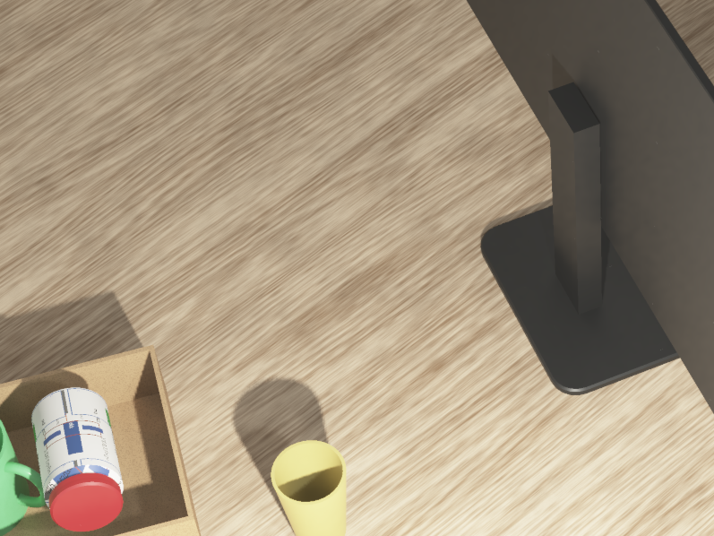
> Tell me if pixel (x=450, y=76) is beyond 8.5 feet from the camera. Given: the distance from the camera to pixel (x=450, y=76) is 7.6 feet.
Nope.
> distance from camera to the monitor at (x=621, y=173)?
6.2 feet.
